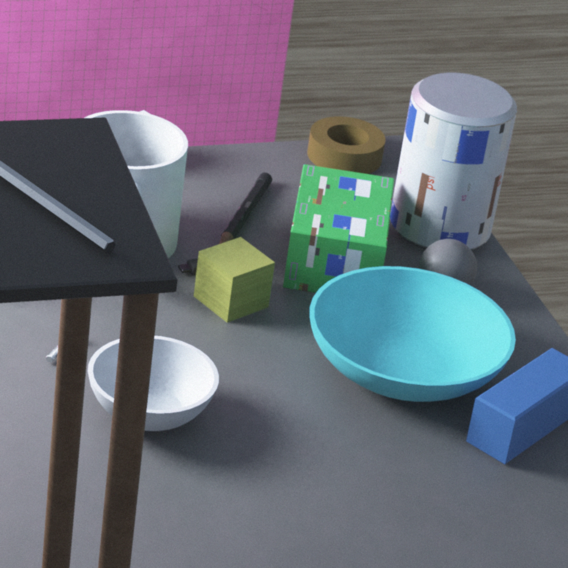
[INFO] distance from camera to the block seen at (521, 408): 1202mm
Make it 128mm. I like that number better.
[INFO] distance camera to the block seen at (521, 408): 1202mm
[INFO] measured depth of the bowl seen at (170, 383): 1228mm
